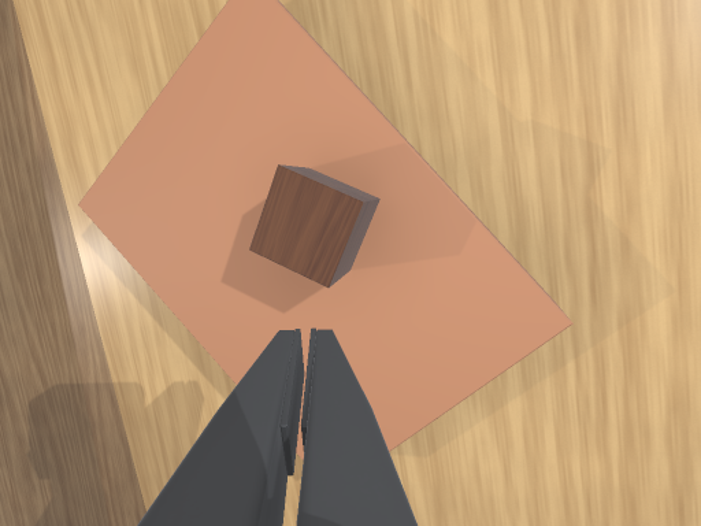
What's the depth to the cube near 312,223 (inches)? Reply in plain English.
Roughly 6 in.
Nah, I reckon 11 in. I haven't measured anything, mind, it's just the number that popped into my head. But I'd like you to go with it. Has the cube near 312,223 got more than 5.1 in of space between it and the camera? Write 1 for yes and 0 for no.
1
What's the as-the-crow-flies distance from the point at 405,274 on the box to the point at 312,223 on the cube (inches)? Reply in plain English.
It comes to 2.1 in.
